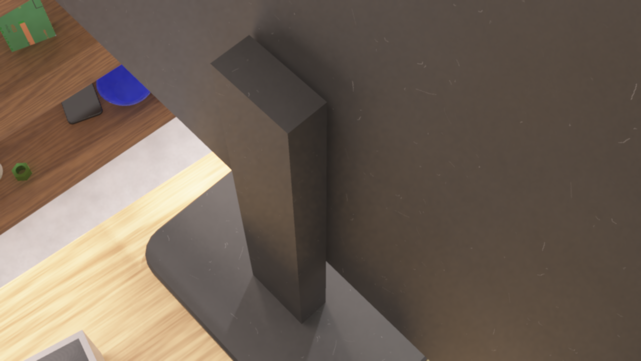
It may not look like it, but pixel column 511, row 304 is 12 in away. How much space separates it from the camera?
12 in
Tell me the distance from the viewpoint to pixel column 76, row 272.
20.6 in
